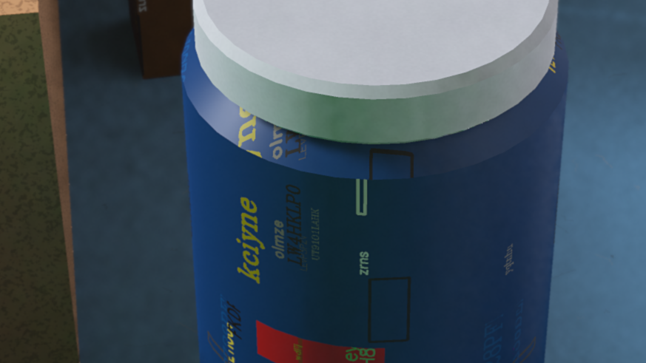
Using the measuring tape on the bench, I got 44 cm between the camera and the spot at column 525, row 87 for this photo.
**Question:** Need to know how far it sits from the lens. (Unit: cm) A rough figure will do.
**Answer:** 44

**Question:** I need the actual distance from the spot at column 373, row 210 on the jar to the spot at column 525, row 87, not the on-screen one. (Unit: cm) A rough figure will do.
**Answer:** 4

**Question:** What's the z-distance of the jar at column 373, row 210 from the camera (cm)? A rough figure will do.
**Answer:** 44

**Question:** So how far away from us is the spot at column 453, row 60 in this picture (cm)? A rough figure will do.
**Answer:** 43

